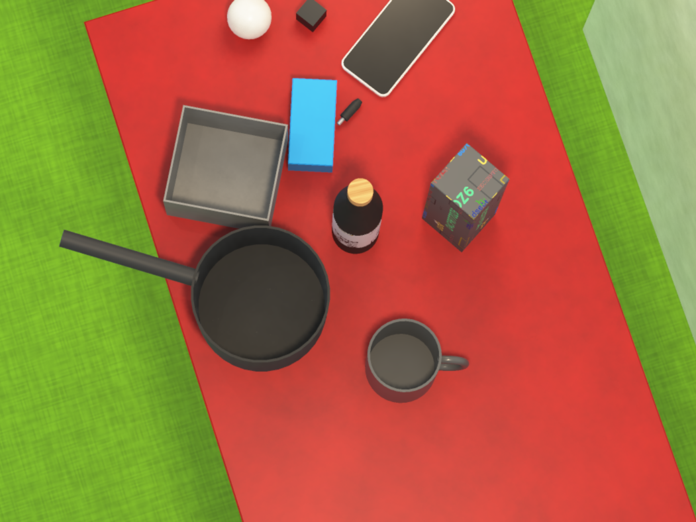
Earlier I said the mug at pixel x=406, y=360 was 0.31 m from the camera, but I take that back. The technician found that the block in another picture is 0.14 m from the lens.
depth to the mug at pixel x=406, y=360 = 2.88 m
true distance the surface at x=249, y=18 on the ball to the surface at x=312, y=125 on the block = 0.16 m
